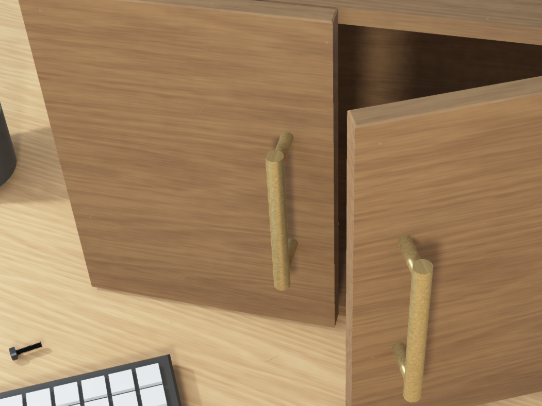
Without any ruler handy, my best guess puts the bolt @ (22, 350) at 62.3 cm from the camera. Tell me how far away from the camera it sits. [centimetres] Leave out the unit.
74.1

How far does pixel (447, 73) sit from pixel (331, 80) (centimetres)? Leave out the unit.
23.2

